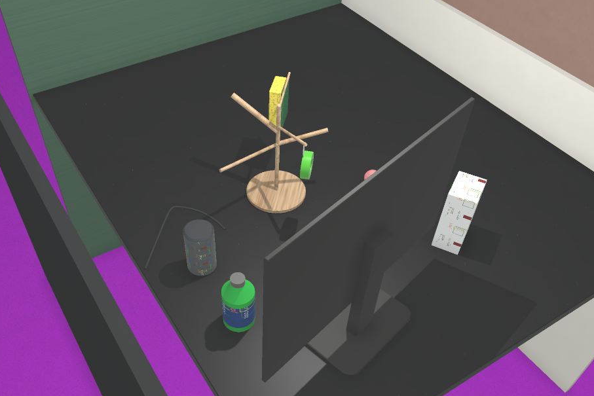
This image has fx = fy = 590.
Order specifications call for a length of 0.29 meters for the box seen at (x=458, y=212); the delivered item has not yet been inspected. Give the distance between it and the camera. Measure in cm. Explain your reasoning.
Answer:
Physical size ≈ 18.5 cm
Edge pixels: (443, 249), (472, 175)
Size in pixels = sqrt((472 - 443)^2 + (249 - 175)^2) = 79 px
Distance = focal length * physical size / size in pixels = 590 * 18.5 / 79 = 138.2 cm
